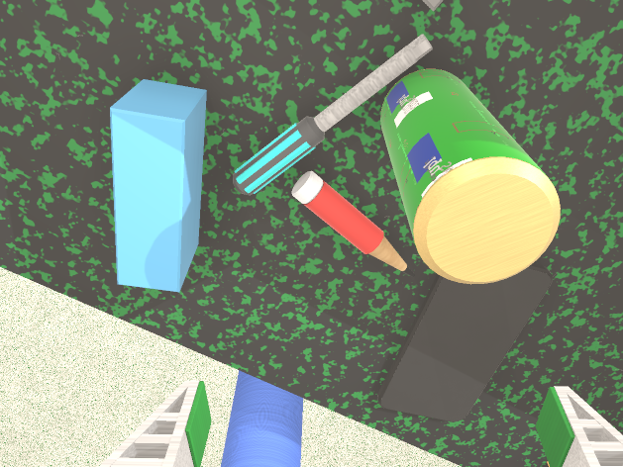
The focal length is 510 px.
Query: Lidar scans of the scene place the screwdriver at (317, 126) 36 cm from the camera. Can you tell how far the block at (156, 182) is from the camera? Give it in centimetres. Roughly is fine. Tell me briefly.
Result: The camera sees the block at (156, 182) at a depth of 33 cm.
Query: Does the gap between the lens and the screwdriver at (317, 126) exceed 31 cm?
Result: yes
